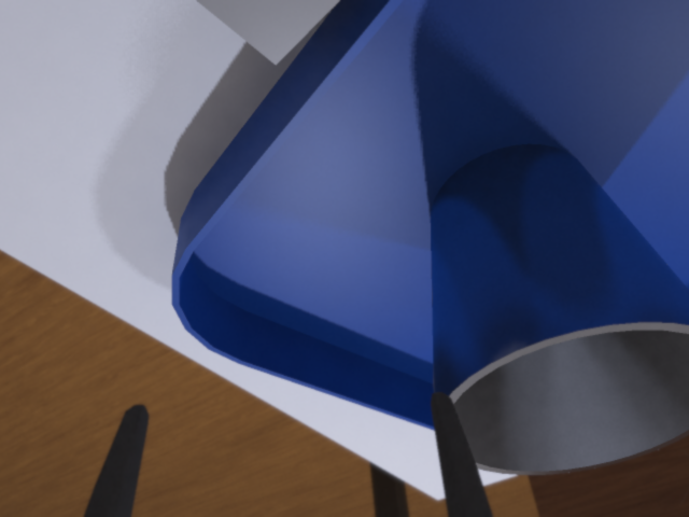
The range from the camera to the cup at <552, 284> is 16.2 centimeters.
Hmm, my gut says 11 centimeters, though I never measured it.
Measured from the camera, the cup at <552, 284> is 16.2 centimeters away.
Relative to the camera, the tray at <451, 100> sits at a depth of 20.1 centimeters.
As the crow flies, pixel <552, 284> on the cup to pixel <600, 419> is 7.9 centimeters.
